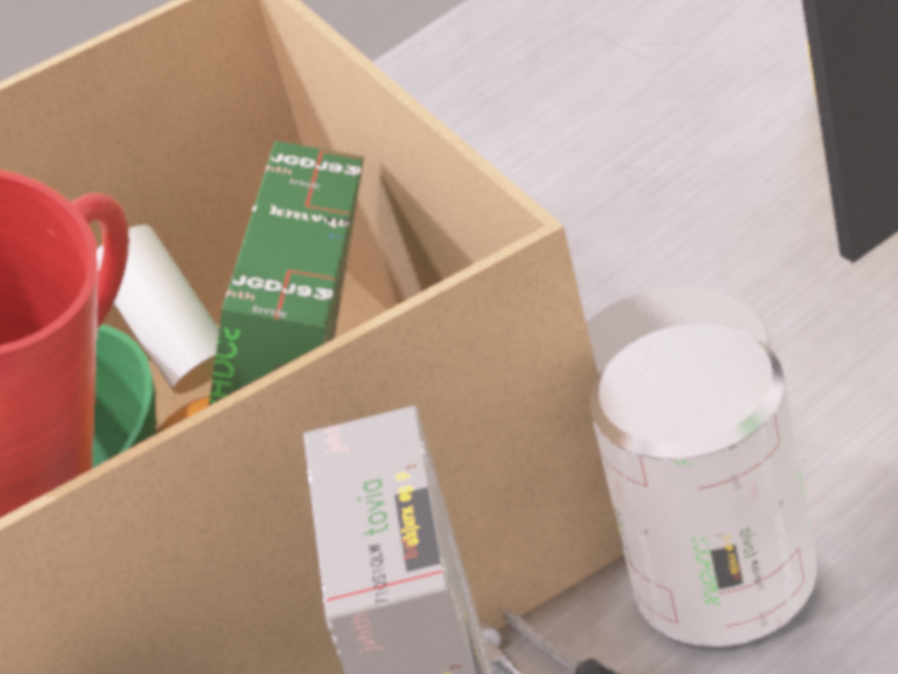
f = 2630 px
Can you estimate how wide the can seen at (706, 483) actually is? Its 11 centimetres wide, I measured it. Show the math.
Actual size = 11.0 cm (from the question)
There's nothing to calculate: the width is 11.0 cm.
